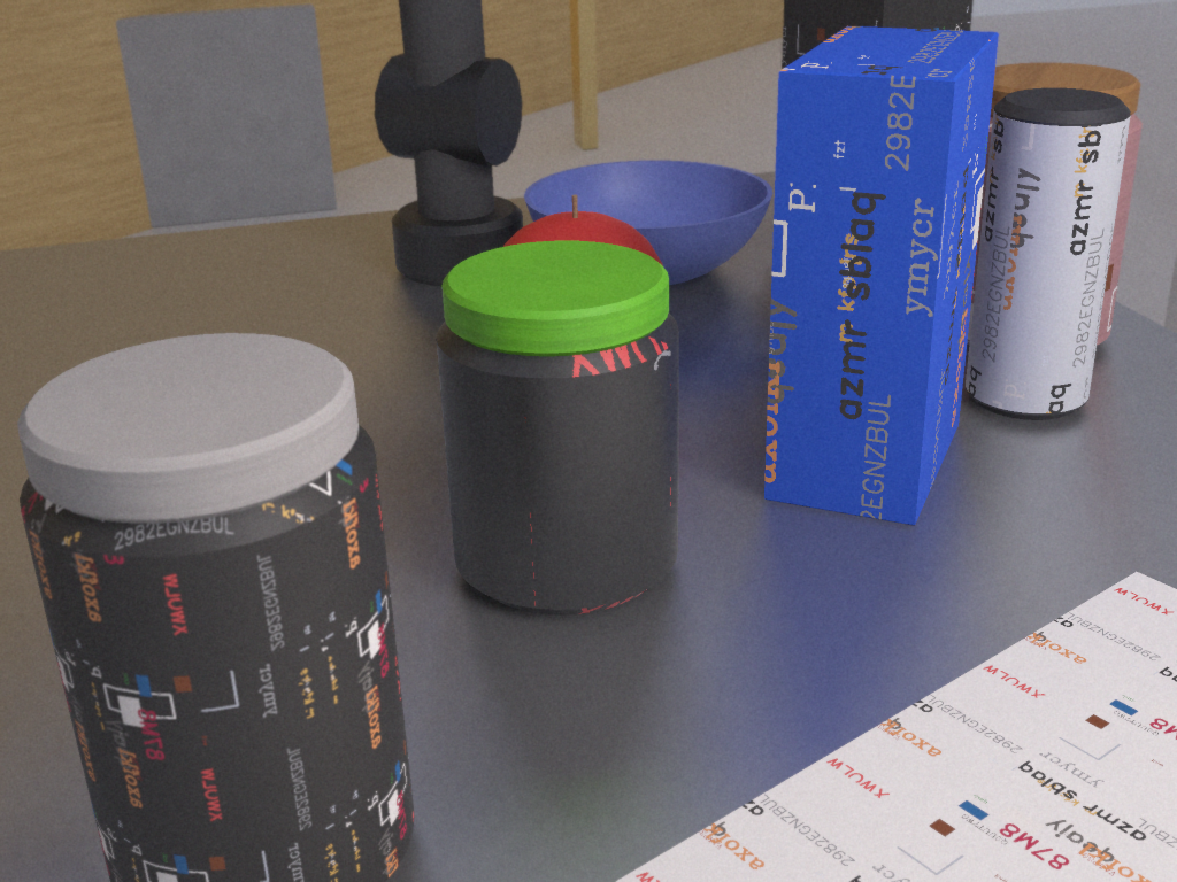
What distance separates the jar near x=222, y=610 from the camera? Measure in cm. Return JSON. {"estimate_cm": 28}
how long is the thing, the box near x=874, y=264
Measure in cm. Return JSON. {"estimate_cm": 19}
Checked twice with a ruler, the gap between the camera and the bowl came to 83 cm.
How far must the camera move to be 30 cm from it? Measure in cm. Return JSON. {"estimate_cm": 53}
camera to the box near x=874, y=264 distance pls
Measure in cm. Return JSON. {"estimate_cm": 48}
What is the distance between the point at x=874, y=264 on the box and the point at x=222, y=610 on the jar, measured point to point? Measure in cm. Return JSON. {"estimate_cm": 28}
